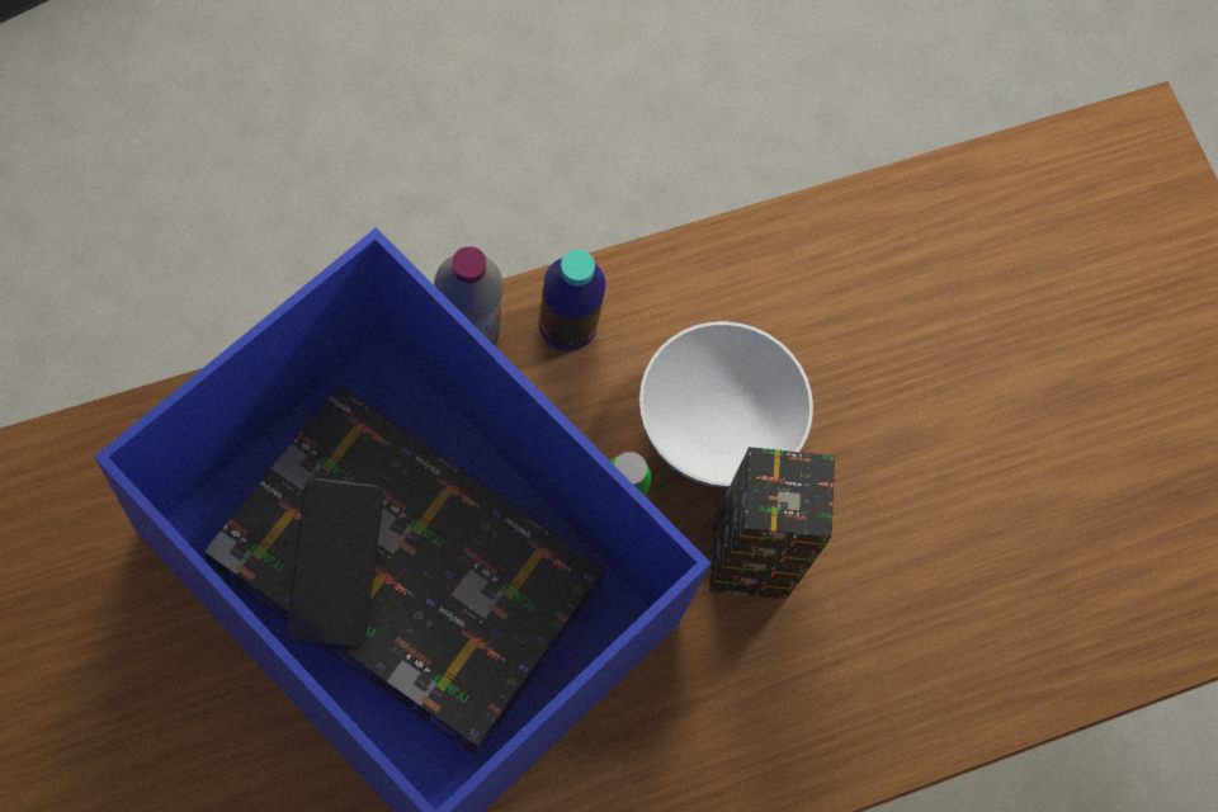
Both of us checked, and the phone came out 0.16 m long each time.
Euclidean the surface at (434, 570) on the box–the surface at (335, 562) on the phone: 0.1 m
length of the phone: 0.16 m
